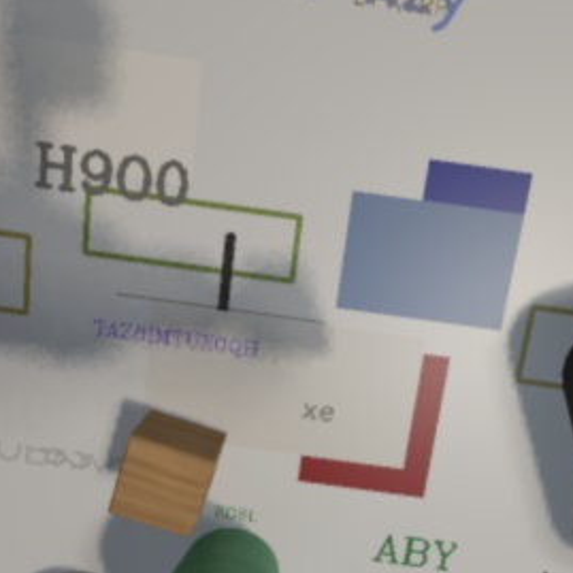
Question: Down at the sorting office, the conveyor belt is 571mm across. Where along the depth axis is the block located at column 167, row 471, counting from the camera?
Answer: 254mm.

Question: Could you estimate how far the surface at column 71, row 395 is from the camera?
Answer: 291mm.

